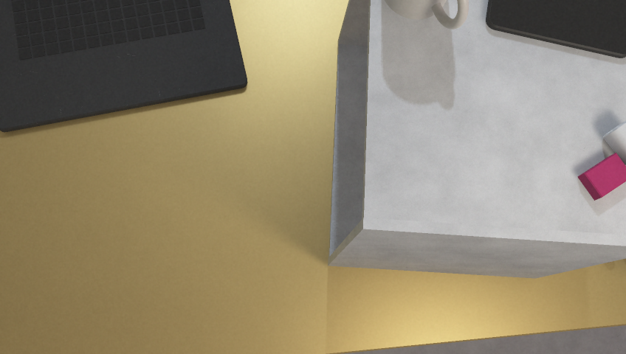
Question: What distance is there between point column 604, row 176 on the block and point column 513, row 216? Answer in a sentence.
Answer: It comes to 9.4 cm.

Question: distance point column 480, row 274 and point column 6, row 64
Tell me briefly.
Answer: Looks like 72.5 cm.

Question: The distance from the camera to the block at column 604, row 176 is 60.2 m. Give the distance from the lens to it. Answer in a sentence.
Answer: It looks closer to 60.2 cm, so I'd double-check that 60.2 m.

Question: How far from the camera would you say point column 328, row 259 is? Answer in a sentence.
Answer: It's roughly 87.5 cm from the lens.

